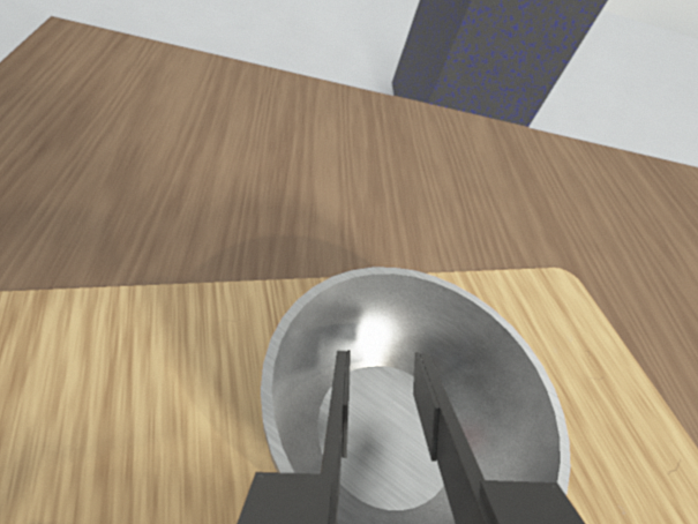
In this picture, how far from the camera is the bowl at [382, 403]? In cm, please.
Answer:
The depth is 16.4 centimeters.
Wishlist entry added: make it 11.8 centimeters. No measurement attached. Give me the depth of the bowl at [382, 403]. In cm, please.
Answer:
Roughly 16.4 centimeters from the viewpoint.
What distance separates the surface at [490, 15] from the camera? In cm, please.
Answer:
That's 123.2 centimeters.
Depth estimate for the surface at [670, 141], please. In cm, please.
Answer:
It's about 235.6 centimeters away.
